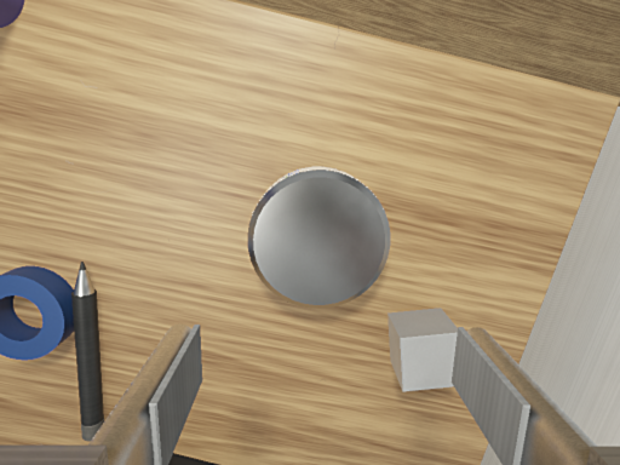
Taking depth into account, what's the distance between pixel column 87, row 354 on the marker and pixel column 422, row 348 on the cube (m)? roughly 0.221 metres
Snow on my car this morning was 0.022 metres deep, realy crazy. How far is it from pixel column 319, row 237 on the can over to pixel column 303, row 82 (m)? Somewhere around 0.097 metres.
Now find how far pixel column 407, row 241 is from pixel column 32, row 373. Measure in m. I get 0.284 metres.
